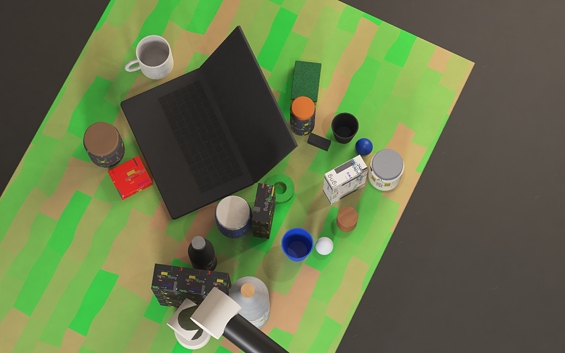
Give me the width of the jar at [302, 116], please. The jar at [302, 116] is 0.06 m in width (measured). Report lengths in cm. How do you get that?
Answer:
True span: about 6.0 cm (from the question)
So the width is 6.0 cm.
